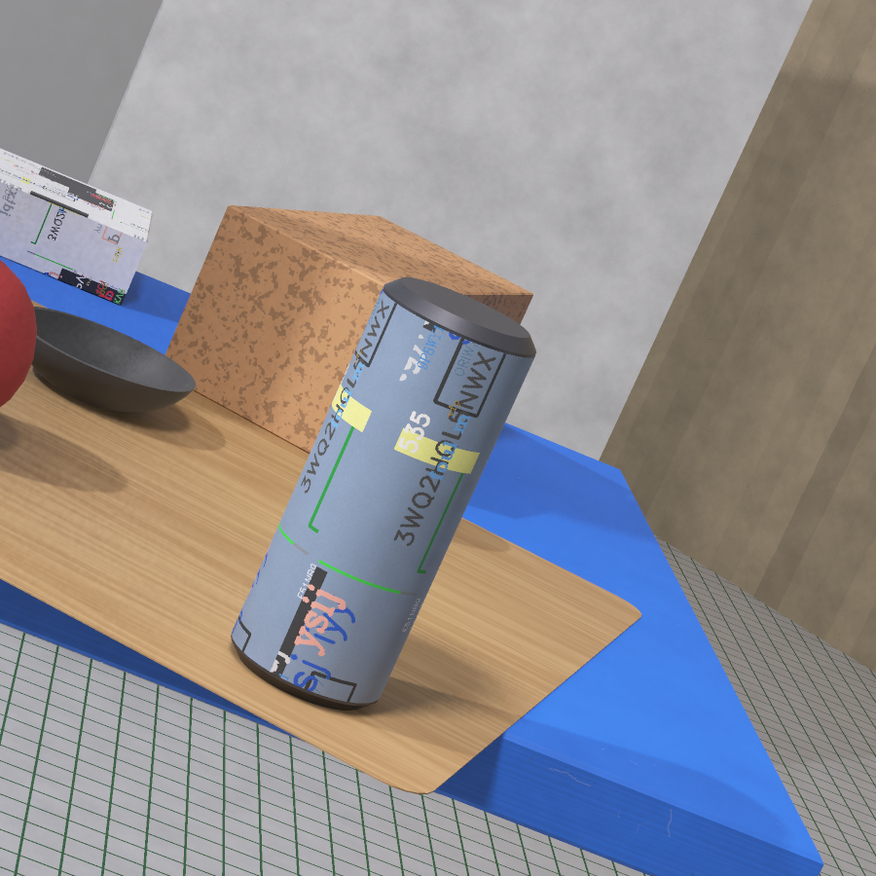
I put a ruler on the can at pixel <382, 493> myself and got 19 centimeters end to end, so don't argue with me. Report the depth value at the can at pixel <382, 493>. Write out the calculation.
True size = 19.0 cm (from the question)
Edge pixels: (290, 693), (469, 298)
Size in pixels = sqrt((469 - 290)^2 + (693 - 298)^2) = 434 px
Focal length: about 2770 px
Distance from the camera = focal length * true size / size in pixels = 2770 * 19.0 / 434 = 121.3 cm
